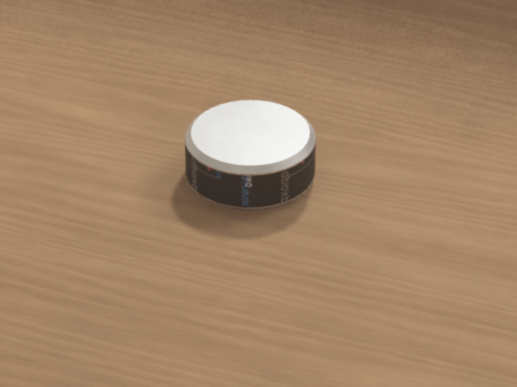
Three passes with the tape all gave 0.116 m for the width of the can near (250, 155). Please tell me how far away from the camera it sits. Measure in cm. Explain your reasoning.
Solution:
Real size ≈ 11.6 cm (as stated)
Edge pixels: (185, 155), (315, 155)
Size in the image = 315 − 185 = 130 px
Focal length ≈ 1800 px
Distance = focal length × real size ÷ size in the image = 1800 × 11.6 ÷ 130 = 160.6 cm
